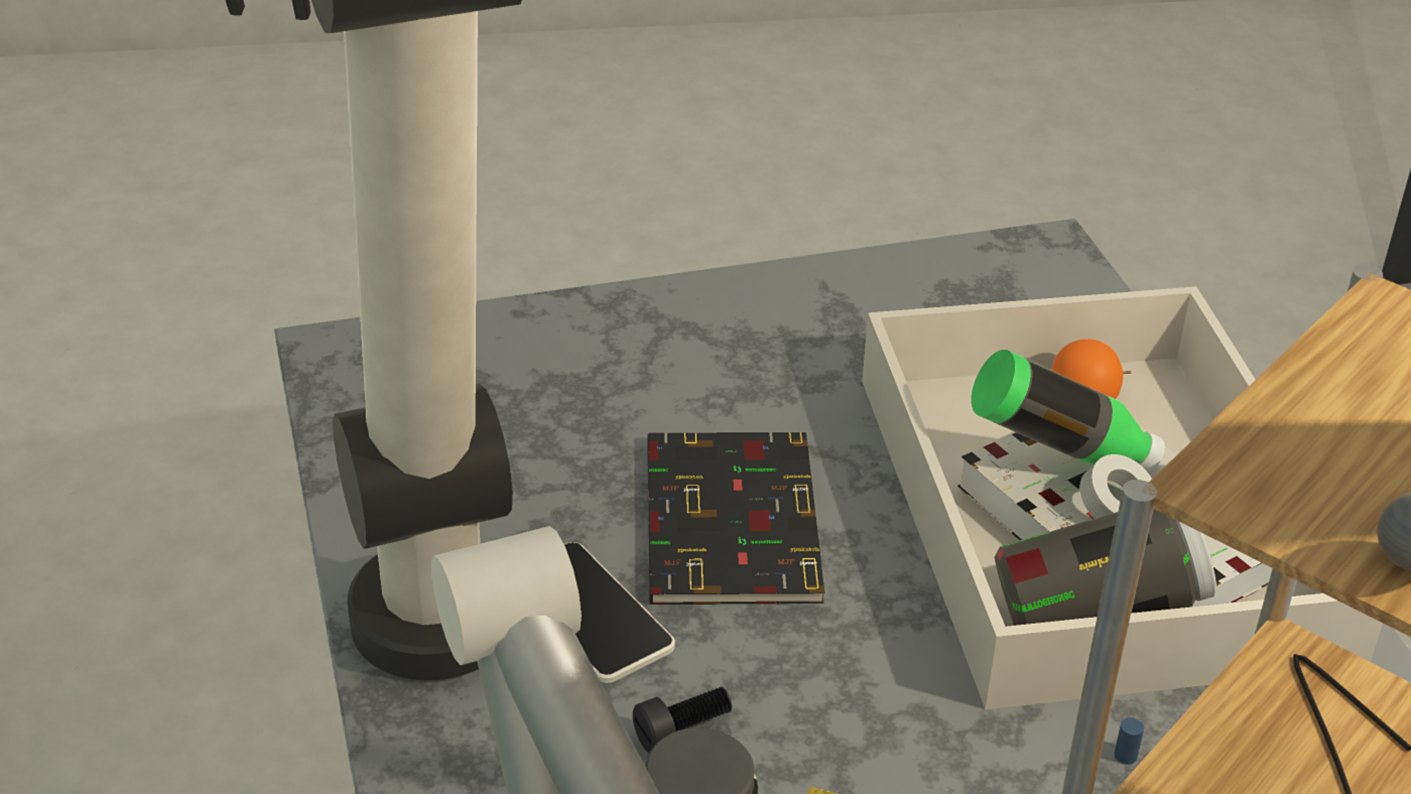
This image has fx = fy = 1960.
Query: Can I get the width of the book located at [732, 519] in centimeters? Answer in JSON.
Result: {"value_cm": 14}
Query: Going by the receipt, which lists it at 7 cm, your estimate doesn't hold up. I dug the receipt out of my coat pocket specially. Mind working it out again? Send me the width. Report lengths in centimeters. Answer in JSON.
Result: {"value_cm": 7}
